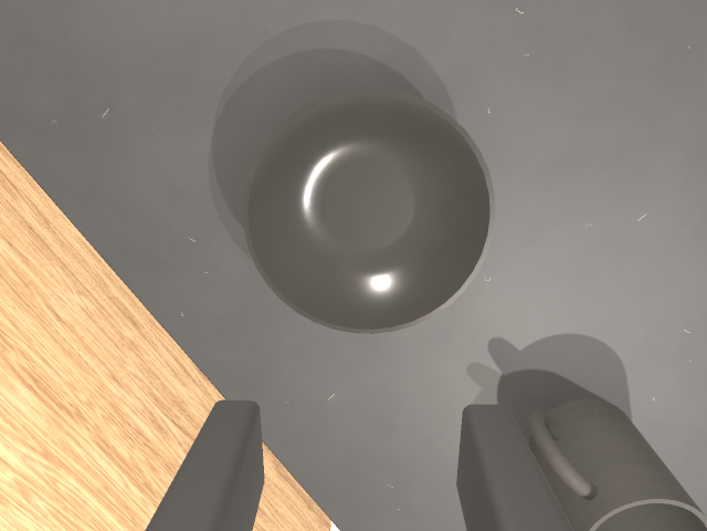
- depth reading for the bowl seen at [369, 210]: 334 mm
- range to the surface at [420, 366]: 376 mm
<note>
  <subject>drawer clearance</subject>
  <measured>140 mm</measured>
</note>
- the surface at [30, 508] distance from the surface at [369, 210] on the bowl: 535 mm
